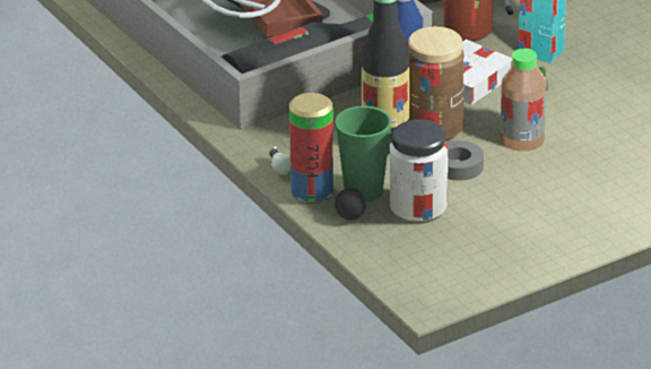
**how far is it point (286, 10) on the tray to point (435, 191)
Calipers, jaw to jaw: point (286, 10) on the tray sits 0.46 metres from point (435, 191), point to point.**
According to the information above, 0.46 metres.

